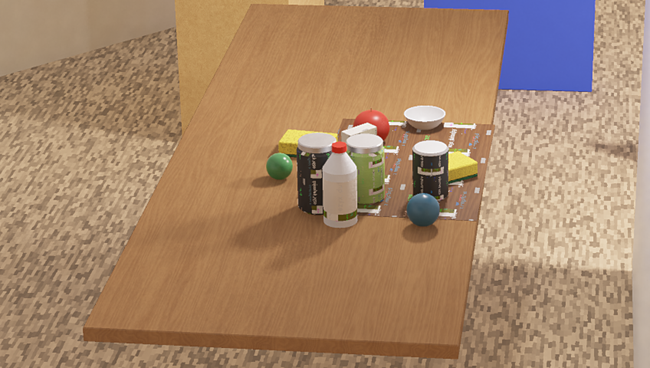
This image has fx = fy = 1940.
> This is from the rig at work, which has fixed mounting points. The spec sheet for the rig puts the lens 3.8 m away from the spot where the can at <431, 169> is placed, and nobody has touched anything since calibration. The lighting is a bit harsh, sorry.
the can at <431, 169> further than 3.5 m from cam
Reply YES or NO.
YES
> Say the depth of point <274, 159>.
3.9 m
